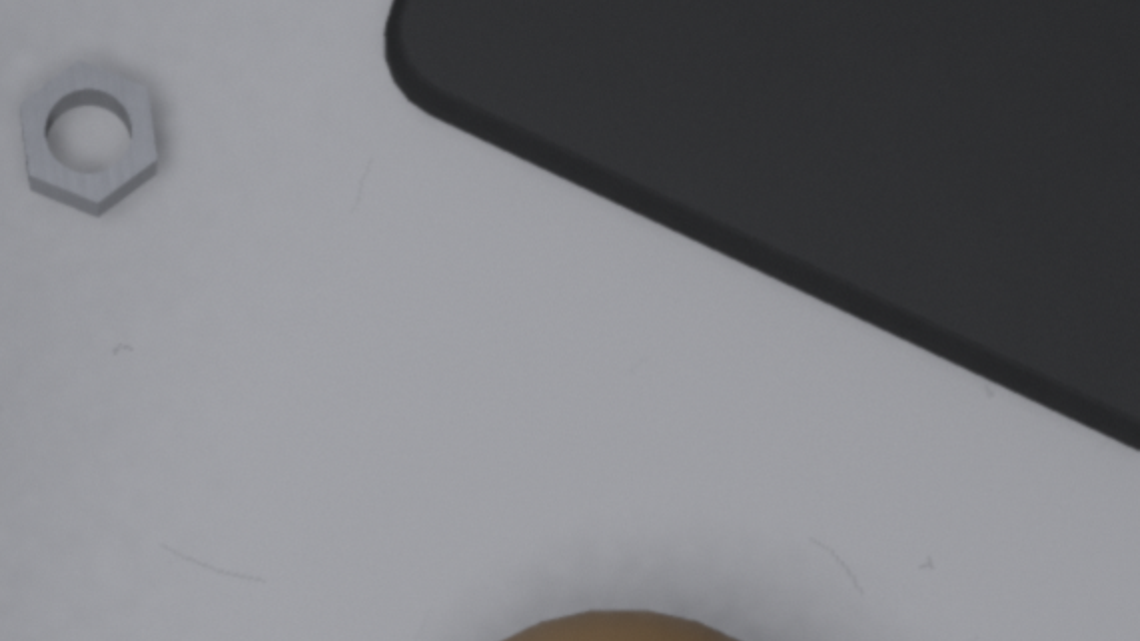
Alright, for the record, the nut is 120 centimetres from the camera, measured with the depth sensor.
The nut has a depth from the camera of 120 centimetres.
